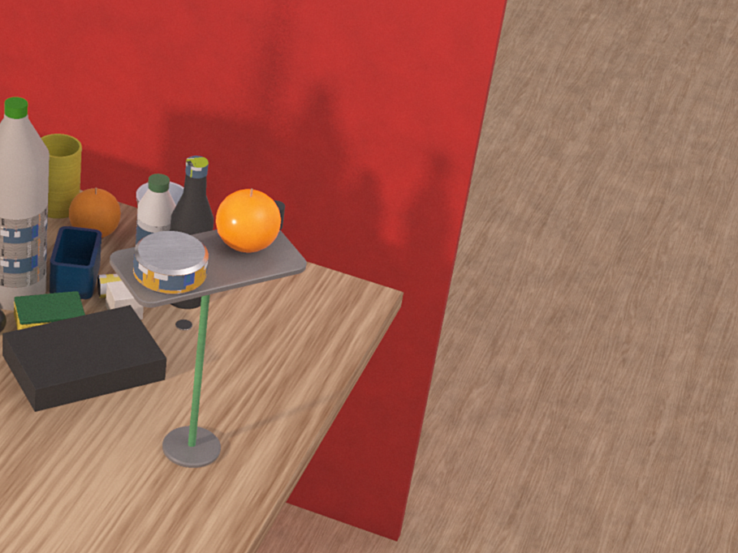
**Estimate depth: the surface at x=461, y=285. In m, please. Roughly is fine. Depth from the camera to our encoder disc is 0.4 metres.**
roughly 3.9 metres

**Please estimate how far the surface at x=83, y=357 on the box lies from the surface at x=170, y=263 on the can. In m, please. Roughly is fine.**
roughly 0.4 metres

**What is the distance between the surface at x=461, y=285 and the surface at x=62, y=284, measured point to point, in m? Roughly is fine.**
roughly 1.6 metres

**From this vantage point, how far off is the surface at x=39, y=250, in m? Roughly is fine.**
roughly 2.3 metres

